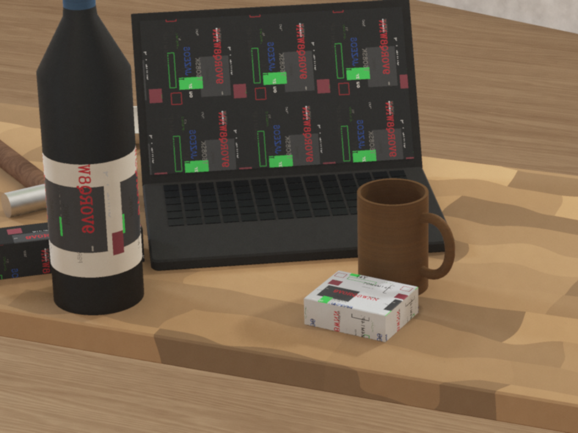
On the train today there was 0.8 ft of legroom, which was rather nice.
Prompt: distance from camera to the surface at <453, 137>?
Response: That's 14.8 ft.

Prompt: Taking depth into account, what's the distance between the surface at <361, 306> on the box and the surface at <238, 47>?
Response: 1.5 ft or so.

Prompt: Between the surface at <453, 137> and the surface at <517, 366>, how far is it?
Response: Around 8.8 ft, point to point.

